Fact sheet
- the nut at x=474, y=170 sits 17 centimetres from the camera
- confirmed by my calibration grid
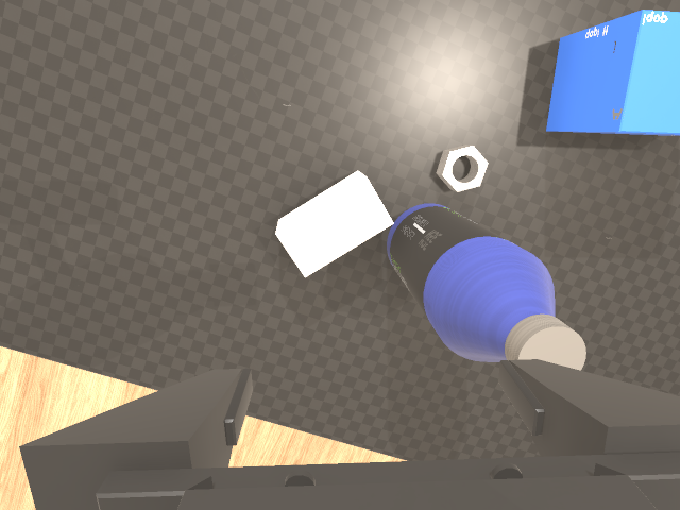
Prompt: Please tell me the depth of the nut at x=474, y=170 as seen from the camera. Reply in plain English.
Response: Relative to the camera, the nut at x=474, y=170 sits at a depth of 17 centimetres.

